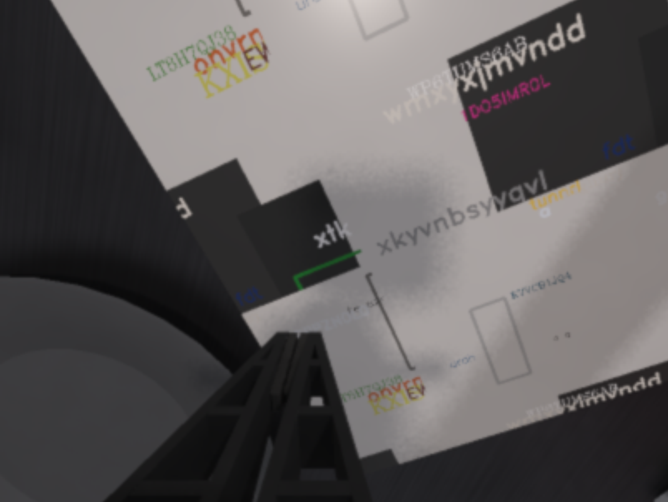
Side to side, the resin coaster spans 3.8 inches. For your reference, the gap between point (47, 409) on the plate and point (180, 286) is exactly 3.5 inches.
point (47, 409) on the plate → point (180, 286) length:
3.5 inches
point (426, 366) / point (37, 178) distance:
6.5 inches
